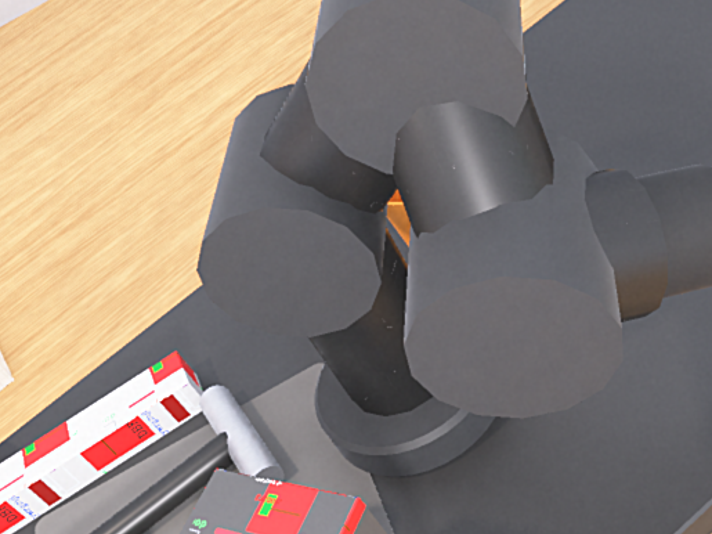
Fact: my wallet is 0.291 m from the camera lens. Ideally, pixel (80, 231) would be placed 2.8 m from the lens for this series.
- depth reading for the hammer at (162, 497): 0.759 m.
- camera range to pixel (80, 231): 2.437 m.
